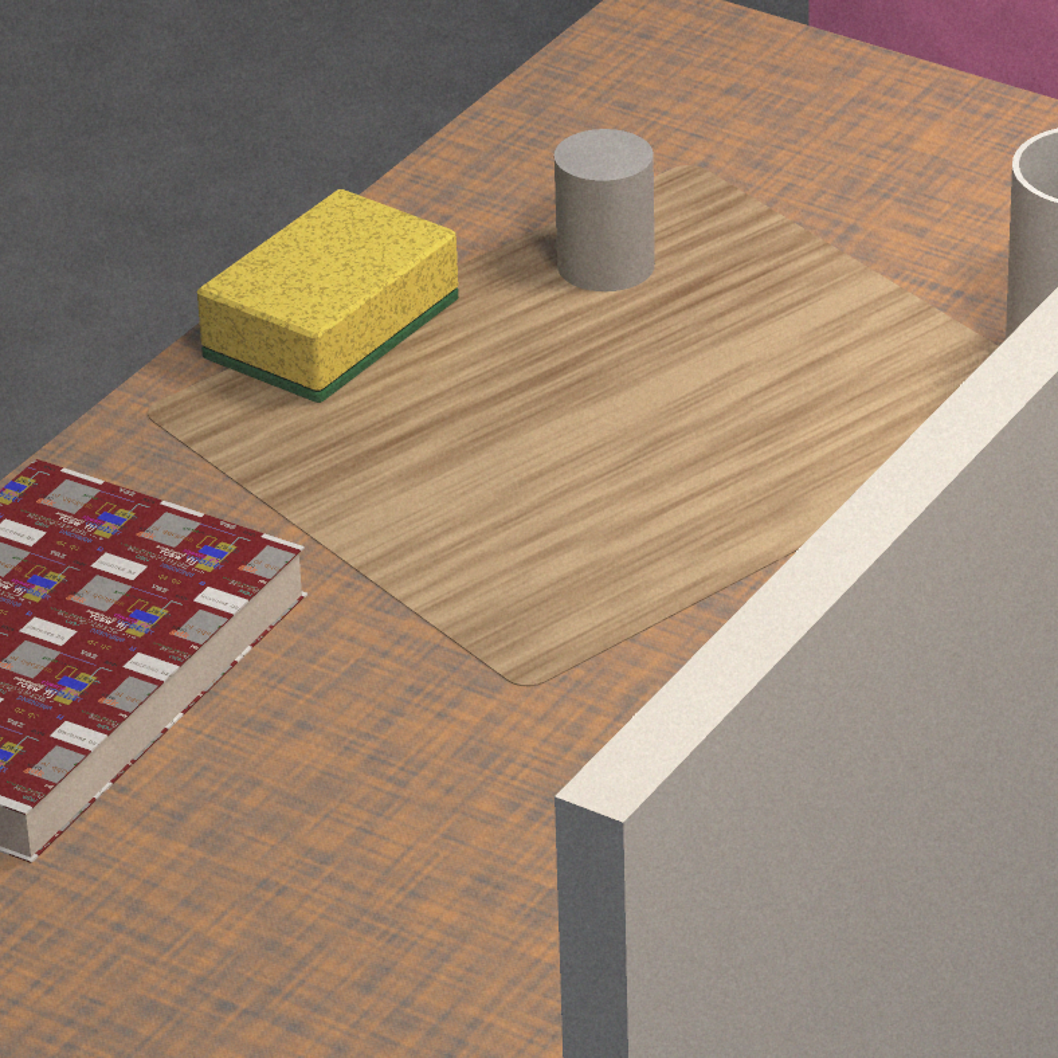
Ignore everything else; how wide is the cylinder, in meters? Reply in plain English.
The width of the cylinder is 0.05 m.
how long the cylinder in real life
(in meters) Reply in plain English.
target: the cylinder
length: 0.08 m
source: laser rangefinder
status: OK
The span of the cylinder along its longest direction is 0.08 m.
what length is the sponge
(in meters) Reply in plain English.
The span of the sponge along its longest direction is 0.12 m.
